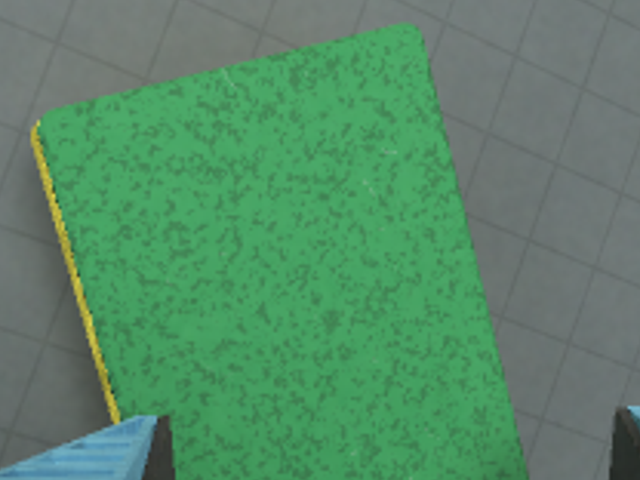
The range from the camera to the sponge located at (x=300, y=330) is 7 inches.
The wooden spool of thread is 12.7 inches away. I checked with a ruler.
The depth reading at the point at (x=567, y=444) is 9.3 inches.
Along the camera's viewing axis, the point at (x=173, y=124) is 6.7 inches out.
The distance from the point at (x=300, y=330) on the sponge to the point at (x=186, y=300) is 0.8 inches.
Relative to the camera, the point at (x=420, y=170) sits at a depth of 7.2 inches.
